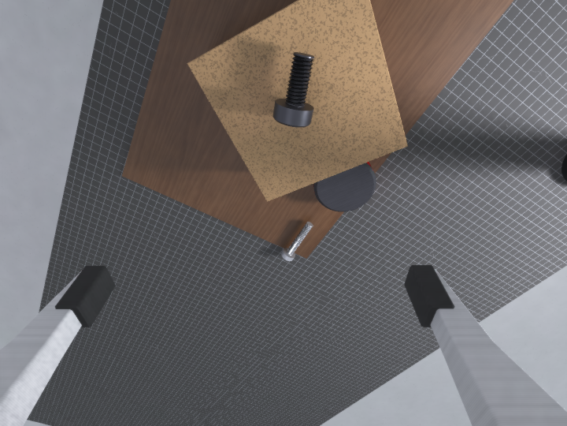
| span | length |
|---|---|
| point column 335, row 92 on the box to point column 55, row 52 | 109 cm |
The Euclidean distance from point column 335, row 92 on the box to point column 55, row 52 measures 109 cm.
